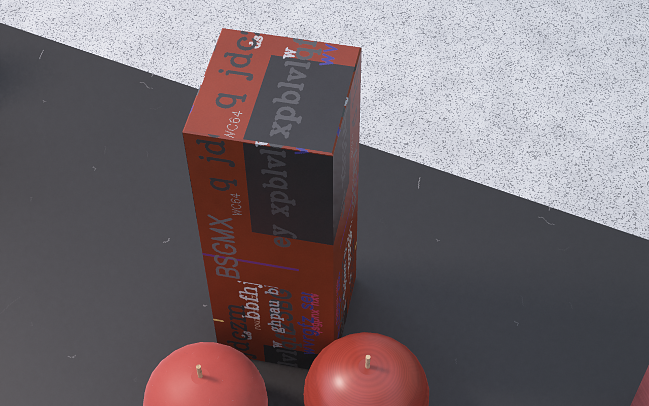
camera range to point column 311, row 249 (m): 0.555
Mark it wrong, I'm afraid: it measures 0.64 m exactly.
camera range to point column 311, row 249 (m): 0.64
